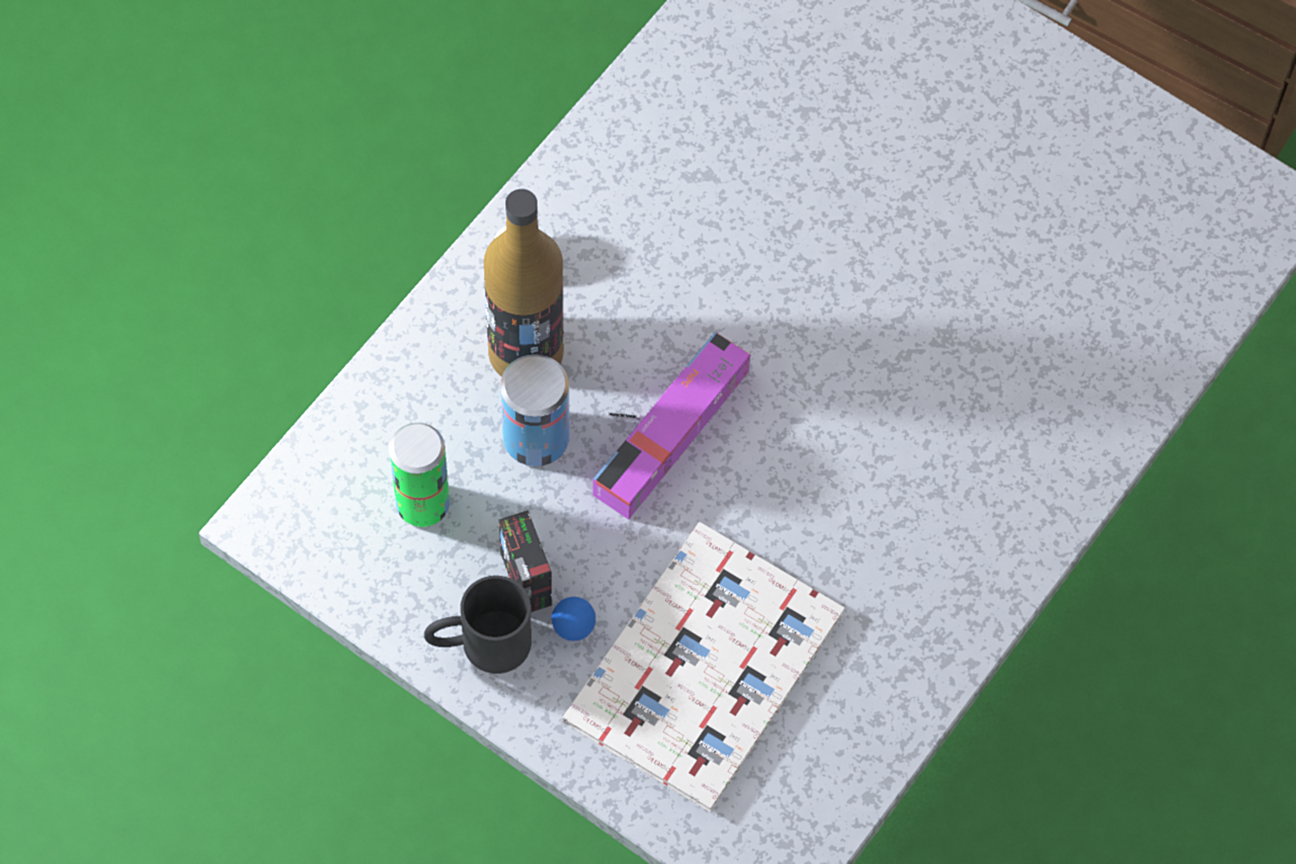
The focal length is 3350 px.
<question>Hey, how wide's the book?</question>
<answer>Roughly 0.17 meters</answer>
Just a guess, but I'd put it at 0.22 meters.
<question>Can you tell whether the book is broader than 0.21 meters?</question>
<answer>No</answer>
